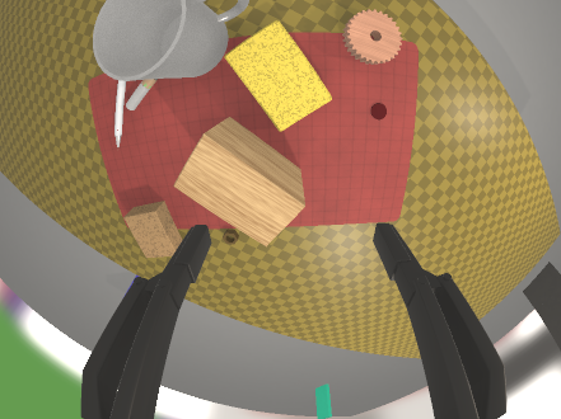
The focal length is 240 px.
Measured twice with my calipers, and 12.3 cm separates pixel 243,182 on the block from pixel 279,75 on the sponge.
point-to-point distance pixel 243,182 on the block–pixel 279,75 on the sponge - 12.3 cm
